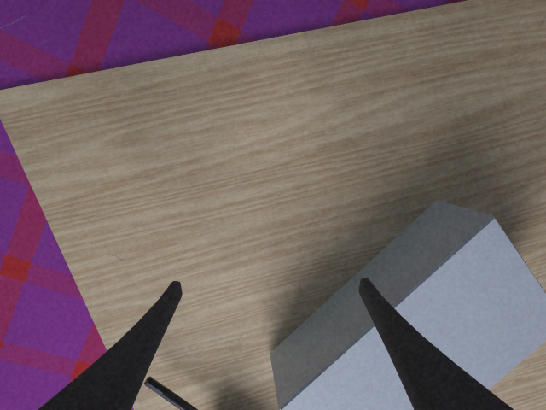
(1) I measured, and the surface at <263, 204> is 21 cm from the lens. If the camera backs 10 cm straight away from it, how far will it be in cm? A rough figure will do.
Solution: 31 cm
